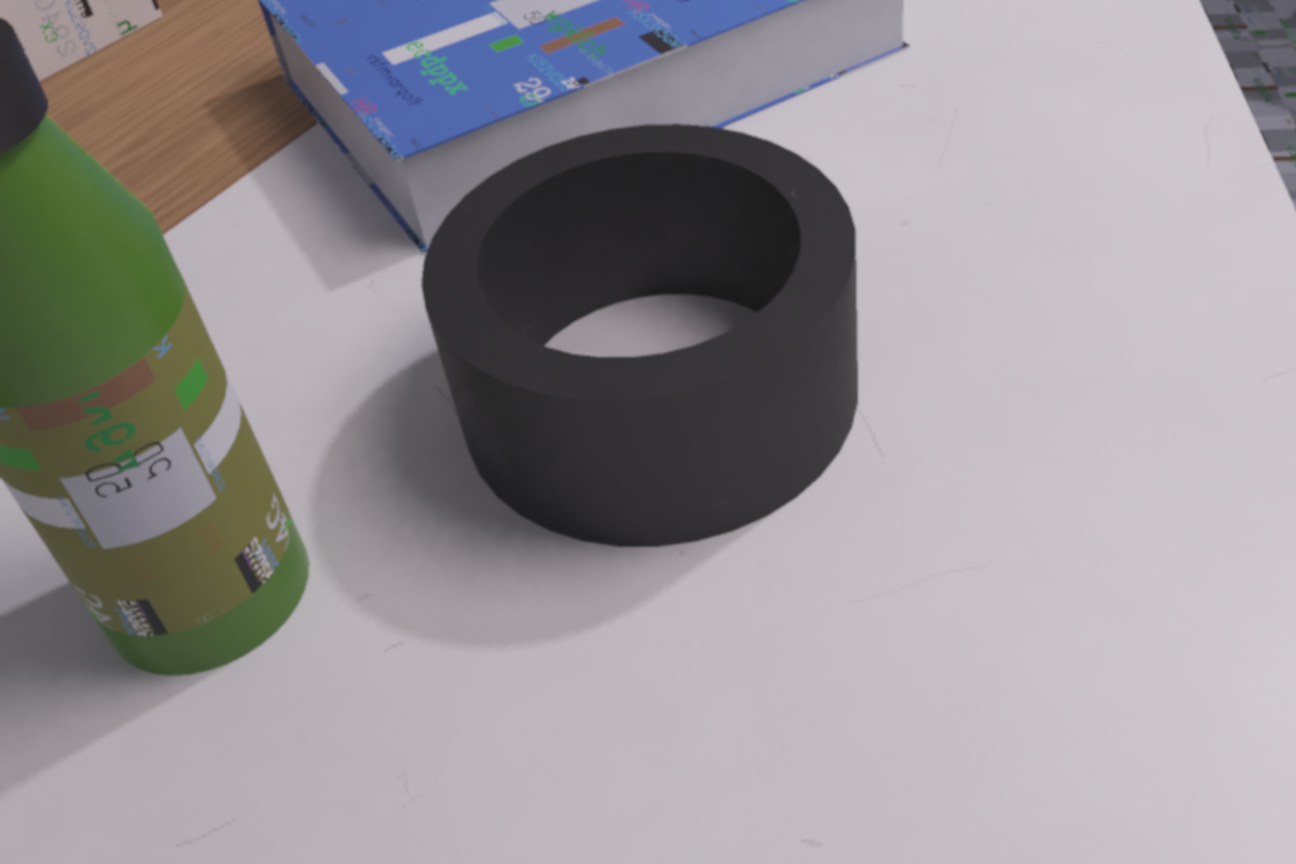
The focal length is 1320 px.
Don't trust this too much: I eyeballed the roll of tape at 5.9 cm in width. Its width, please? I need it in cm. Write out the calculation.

Distance from the camera: about 29.5 cm
Edges: (434, 338), (856, 332)
Size in the image = sqrt((856 - 434)^2 + (338 - 332)^2) = 422 px
Real size = distance from the camera * size in the image / focal length = 29.5 * 422 / 1320 = 9.4 cm
